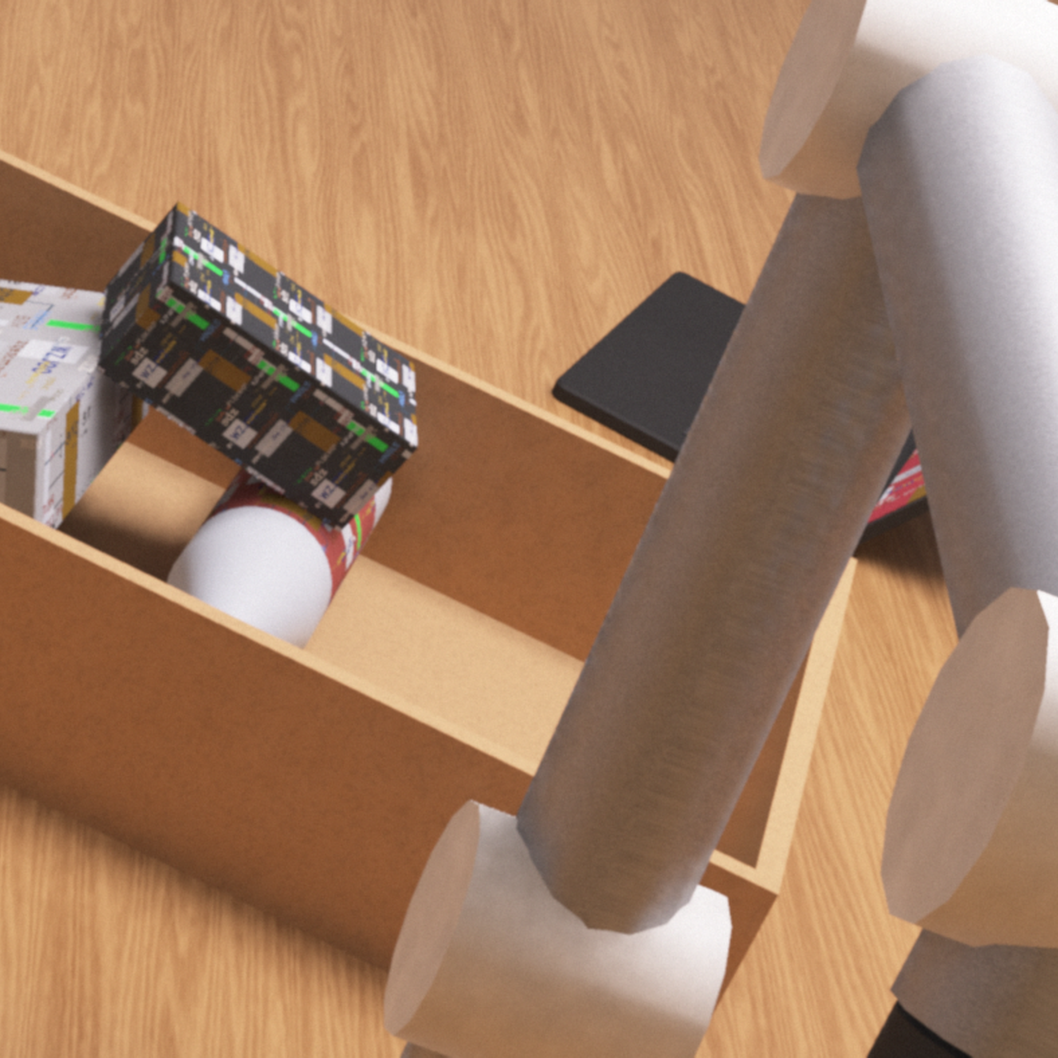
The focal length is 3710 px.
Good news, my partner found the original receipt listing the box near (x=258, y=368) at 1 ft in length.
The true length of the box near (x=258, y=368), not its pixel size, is 1 ft.
